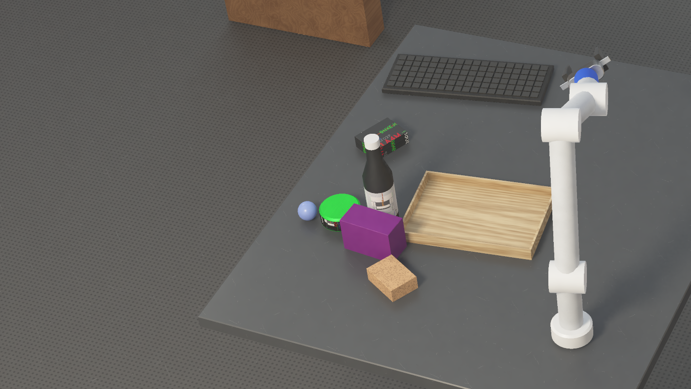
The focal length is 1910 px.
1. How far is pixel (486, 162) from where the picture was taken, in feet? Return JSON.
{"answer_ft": 13.1}
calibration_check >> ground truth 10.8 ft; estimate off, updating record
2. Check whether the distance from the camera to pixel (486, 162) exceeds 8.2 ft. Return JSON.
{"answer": true}
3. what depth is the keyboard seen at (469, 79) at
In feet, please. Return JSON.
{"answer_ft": 11.3}
